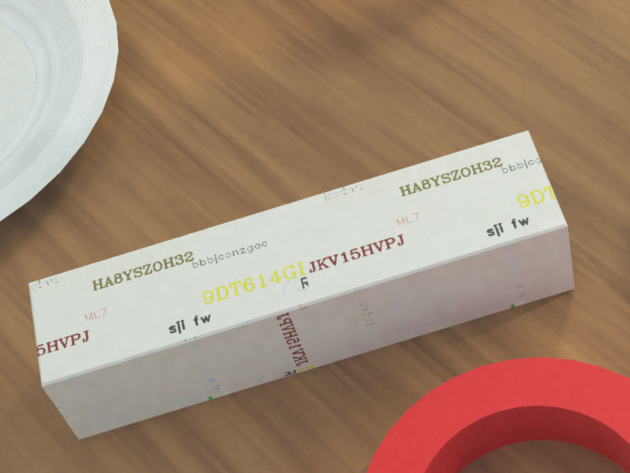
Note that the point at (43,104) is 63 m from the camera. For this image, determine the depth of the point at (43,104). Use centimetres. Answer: About 63.2 cm, going by the photo. Is 63 m a typo?
